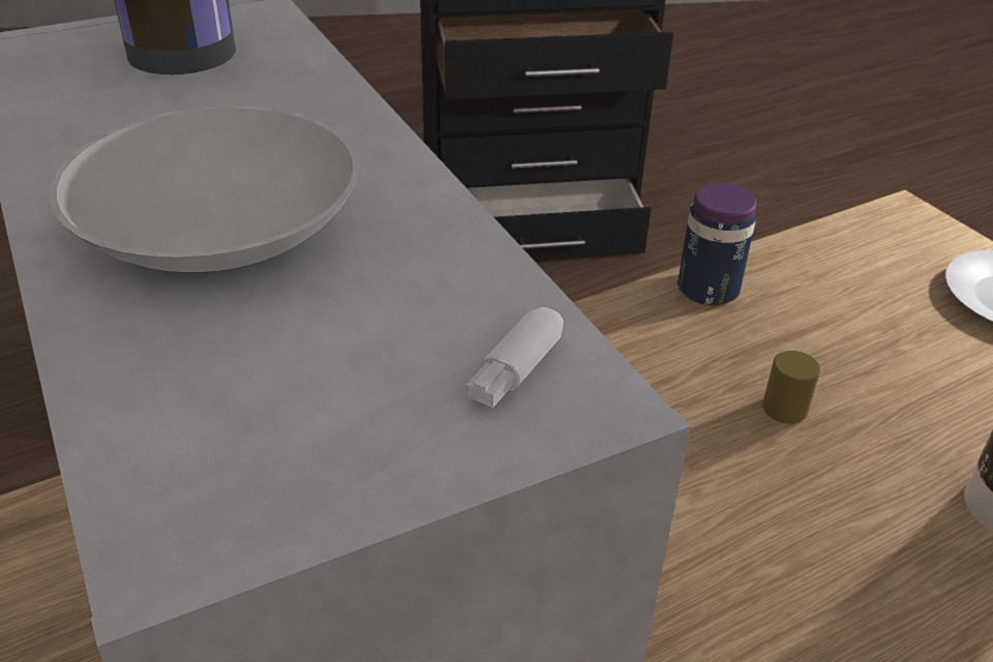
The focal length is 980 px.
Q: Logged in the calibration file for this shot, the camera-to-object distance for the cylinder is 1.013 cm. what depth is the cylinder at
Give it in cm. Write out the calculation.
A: 1.013 cm can't be right, so I'll go by the picture.
Real span: about 7.5 cm
Opposite edges: (782, 422), (800, 352)
Span in pixels = sqrt((800 - 782)^2 + (422 - 352)^2) = 72 px
Distance from the camera = focal length * real span / span in pixels = 980 * 7.5 / 72 = 102.1 cm
